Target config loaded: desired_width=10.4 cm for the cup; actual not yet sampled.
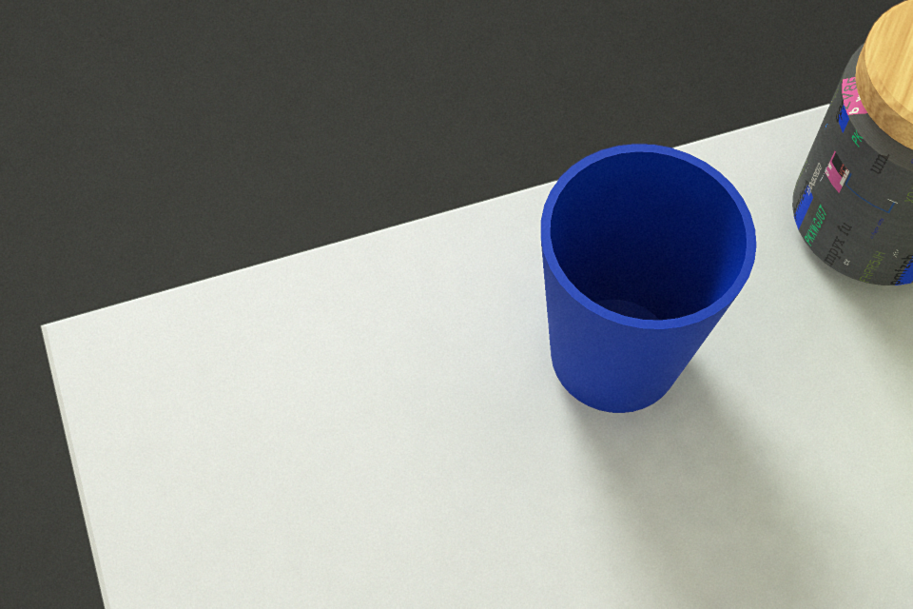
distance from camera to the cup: 47.9 cm
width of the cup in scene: 6.3 cm
